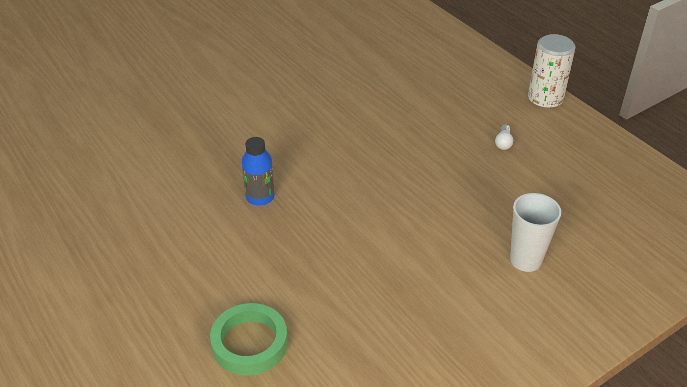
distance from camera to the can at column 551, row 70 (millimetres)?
about 1464 mm

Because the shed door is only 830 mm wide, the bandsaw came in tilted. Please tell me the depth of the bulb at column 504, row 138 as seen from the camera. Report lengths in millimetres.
about 1416 mm

